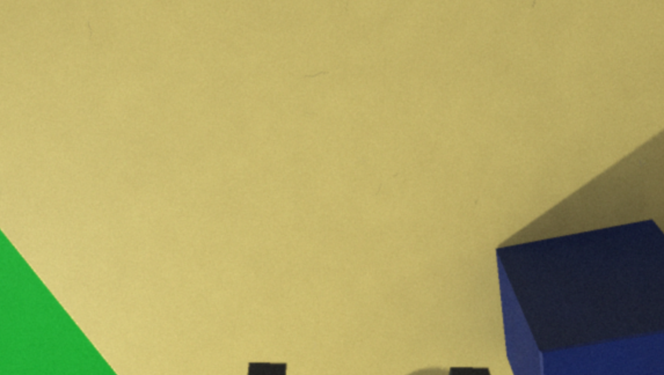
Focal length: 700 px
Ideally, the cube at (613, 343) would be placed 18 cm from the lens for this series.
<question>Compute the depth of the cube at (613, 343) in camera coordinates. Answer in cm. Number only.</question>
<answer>23.4</answer>
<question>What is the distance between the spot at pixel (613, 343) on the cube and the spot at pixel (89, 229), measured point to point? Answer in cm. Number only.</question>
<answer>19.7</answer>
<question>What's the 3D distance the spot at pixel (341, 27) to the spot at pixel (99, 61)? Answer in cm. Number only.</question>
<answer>8.5</answer>
